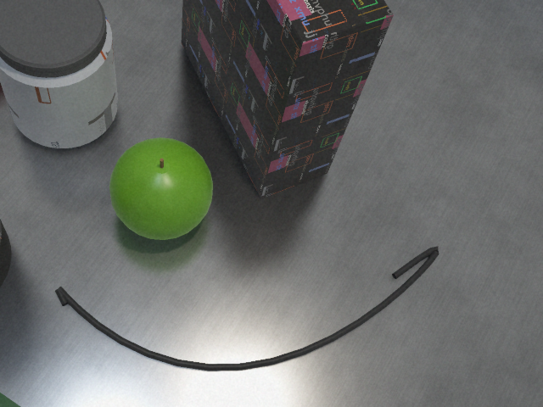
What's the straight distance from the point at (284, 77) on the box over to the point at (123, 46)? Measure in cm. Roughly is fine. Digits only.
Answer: 23
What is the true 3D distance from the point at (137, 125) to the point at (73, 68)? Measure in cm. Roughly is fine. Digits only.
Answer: 11
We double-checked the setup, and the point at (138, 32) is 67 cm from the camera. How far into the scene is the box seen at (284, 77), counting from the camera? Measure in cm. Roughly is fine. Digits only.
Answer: 48
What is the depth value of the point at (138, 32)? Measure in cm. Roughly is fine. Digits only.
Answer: 67
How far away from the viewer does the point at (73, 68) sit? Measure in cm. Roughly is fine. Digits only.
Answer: 53
